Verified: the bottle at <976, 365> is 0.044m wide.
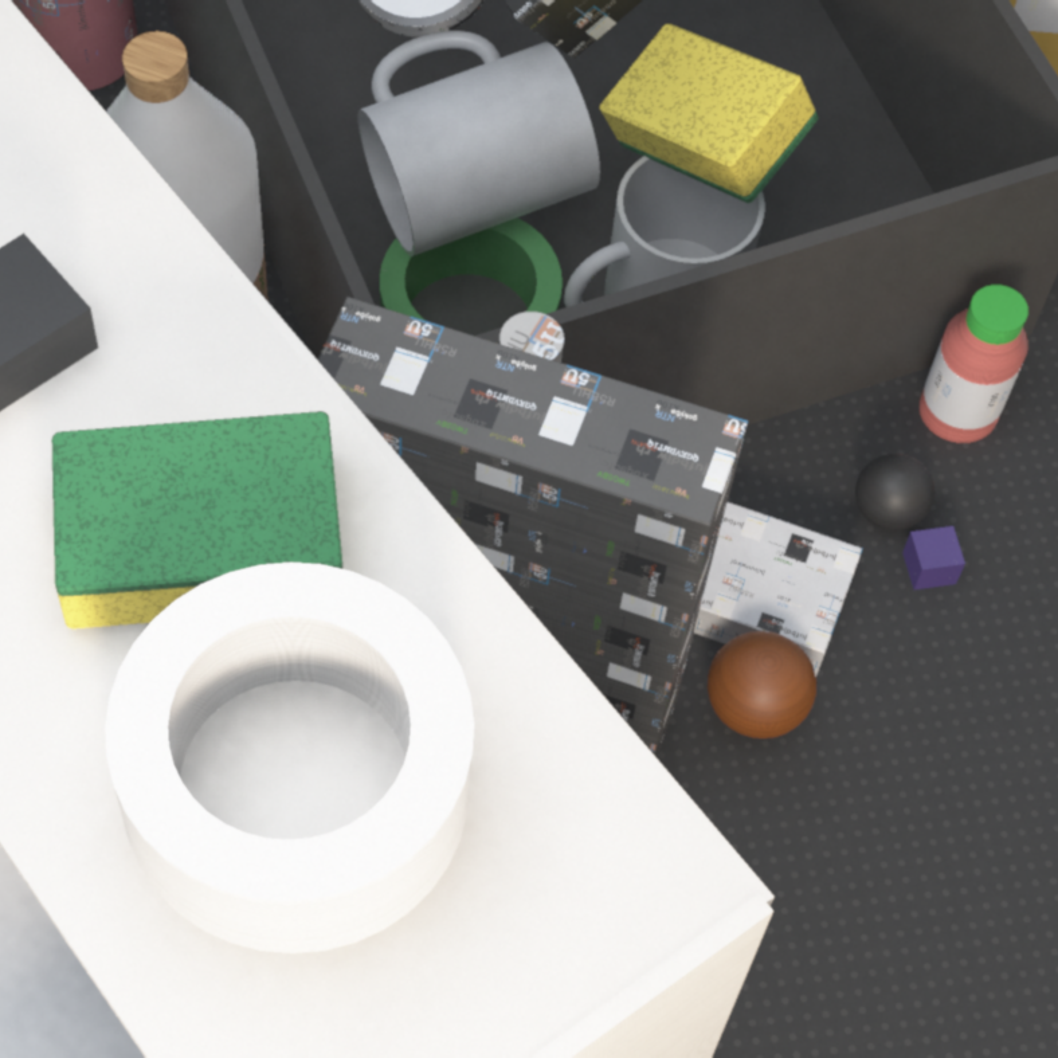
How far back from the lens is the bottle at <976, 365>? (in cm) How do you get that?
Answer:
Physical span ≈ 4.4 cm, as given
Endpoints: (939, 347), (1015, 379)
Apparent span = √((1015 - 939)² + (379 - 347)²) = 82 px
Focal length ≈ 2350 px
Distance from the camera = focal length · physical span / apparent span = 2350 · 4.4 / 82 = 126.1 cm
